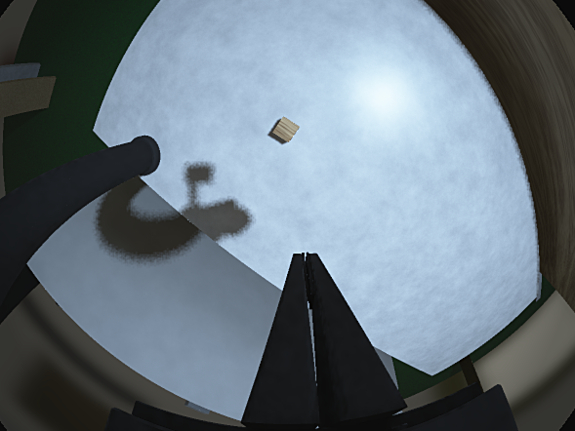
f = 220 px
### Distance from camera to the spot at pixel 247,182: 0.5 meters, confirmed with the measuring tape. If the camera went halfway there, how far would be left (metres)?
0.25 meters.

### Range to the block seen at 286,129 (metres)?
About 0.406 meters.

